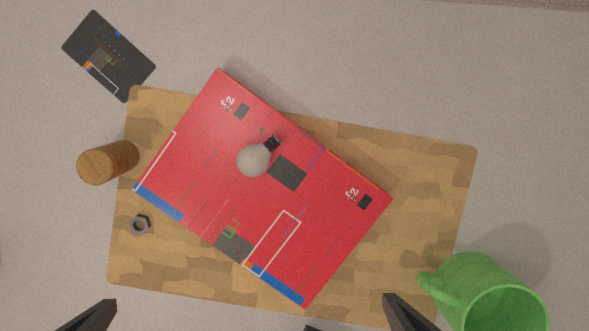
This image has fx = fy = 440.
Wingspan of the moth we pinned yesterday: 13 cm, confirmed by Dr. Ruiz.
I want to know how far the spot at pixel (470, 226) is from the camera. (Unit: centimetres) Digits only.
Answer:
49.7
